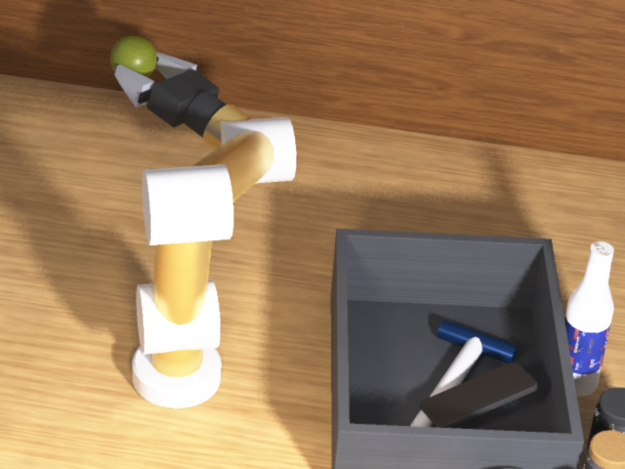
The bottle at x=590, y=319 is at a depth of 2.4 m.
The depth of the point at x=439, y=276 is 2.6 m.
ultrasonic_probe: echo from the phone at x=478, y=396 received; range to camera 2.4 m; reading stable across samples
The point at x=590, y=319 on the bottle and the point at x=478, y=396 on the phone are 0.2 m apart.
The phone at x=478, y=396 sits 2.4 m from the camera.
